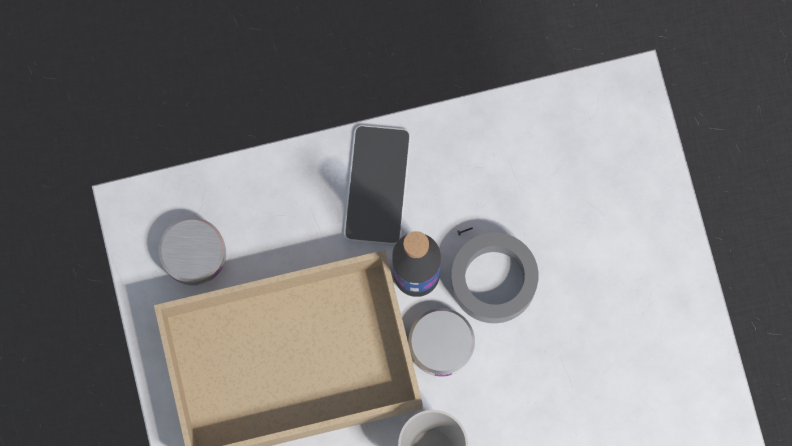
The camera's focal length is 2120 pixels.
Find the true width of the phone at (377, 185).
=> 7 cm
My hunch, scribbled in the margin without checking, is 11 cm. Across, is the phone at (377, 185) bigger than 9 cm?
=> no
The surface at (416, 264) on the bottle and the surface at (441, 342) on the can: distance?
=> 16 cm
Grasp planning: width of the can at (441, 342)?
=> 8 cm
